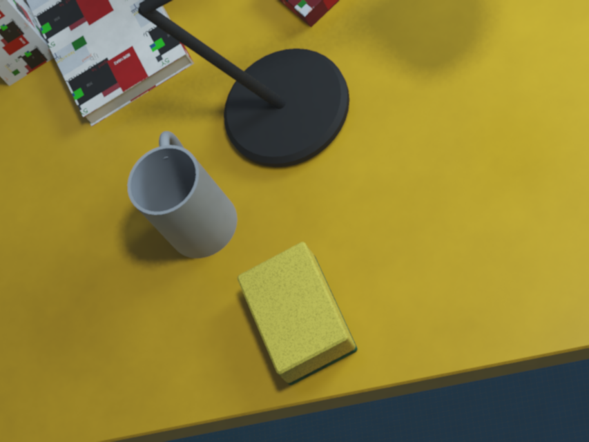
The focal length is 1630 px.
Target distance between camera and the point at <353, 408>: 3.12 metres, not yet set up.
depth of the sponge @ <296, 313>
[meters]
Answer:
1.49
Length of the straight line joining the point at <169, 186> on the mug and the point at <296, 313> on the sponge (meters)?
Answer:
0.2
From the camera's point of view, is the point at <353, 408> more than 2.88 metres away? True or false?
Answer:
False
